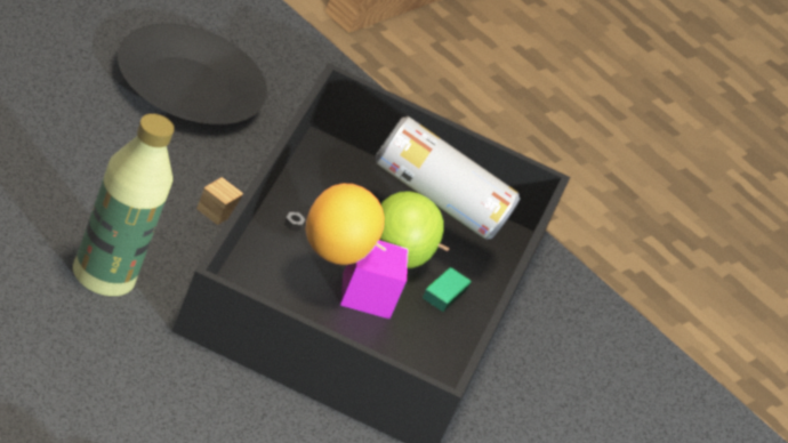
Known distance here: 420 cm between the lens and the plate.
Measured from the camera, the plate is 420 cm away.
